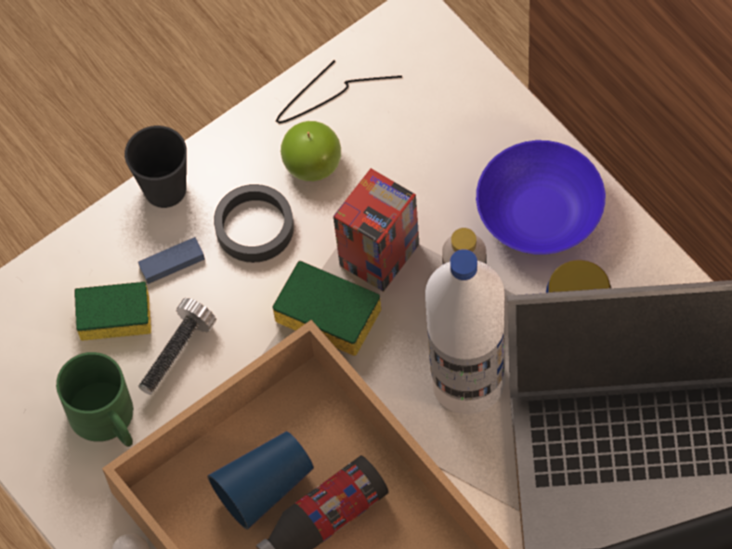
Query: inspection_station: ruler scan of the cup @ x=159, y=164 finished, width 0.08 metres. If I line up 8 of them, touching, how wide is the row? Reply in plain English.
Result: That comes to 0.64 metres.
